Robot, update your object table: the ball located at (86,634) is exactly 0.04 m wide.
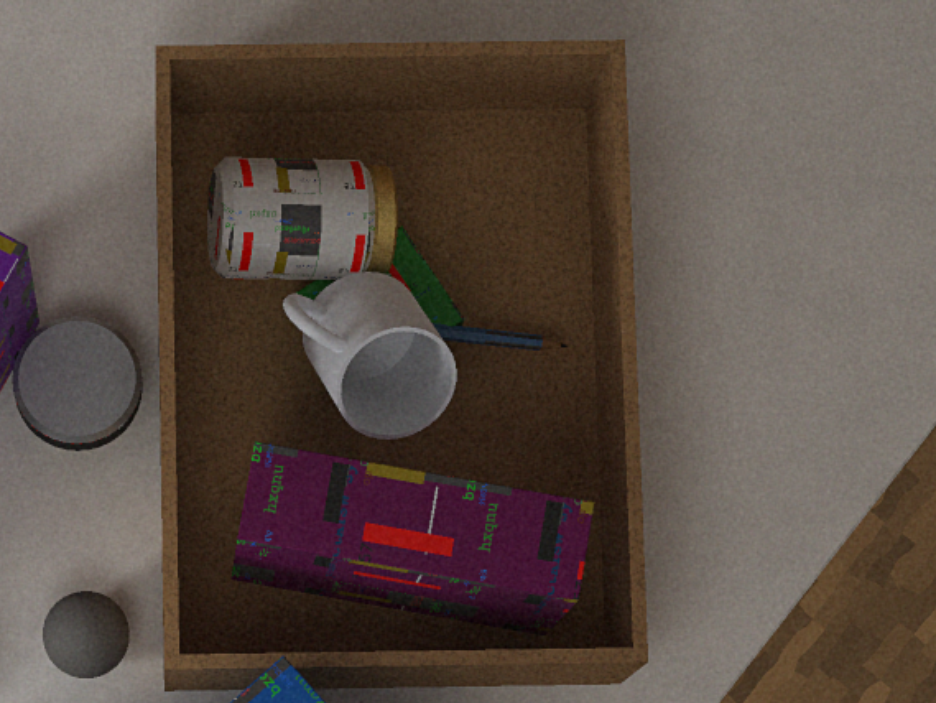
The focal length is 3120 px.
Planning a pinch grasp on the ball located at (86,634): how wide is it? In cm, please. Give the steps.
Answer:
Actual size ≈ 4.0 cm (from the question)
No estimate is needed, so the answer is 4.0 cm.
